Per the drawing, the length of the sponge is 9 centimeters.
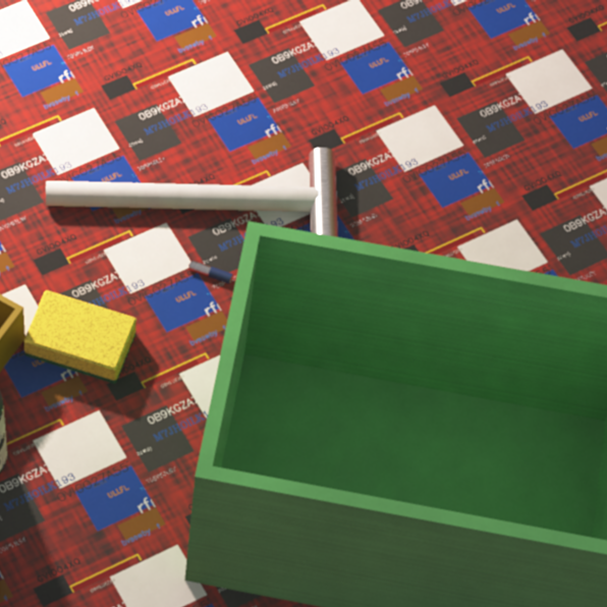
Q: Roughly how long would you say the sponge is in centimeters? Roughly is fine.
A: 9 centimeters
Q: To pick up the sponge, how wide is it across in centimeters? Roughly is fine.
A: 6 centimeters
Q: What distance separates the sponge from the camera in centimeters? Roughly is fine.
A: 187 centimeters
